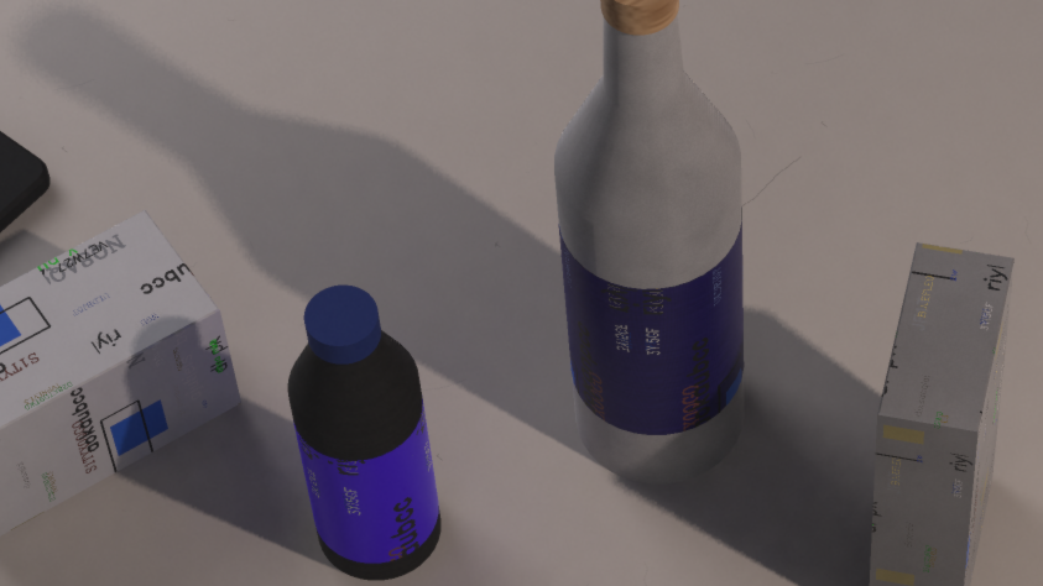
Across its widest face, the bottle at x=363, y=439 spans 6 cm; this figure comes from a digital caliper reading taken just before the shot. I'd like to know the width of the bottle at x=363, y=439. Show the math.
Real size ≈ 6.0 cm, as given
No estimate is needed, so the answer is 6.0 cm.
